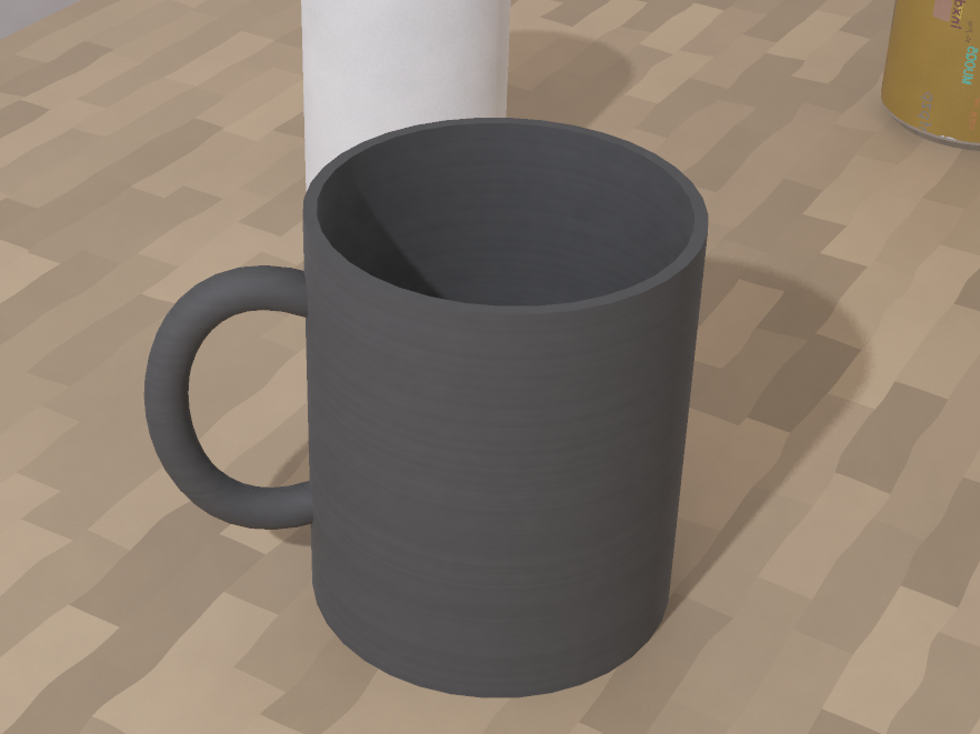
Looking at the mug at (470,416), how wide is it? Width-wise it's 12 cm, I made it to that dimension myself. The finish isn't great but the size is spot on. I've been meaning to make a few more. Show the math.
Real size = 12.0 cm (as stated)
So the width is 12.0 cm.
